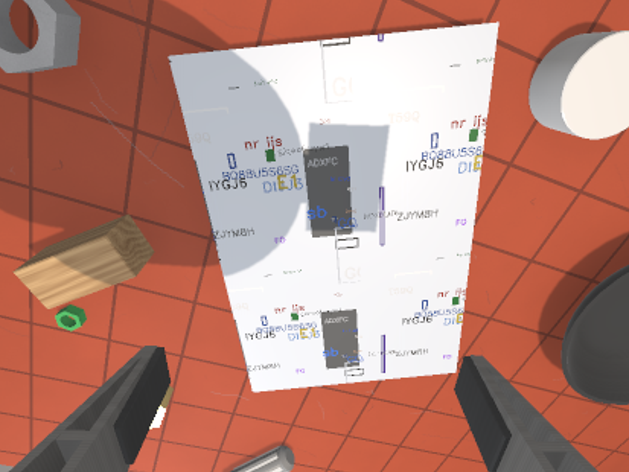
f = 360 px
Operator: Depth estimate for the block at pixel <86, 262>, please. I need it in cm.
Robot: ~17.2 cm
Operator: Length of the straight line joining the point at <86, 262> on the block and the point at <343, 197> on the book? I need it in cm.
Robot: ~12.5 cm
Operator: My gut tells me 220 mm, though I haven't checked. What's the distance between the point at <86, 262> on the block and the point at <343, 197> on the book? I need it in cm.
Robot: ~12.5 cm
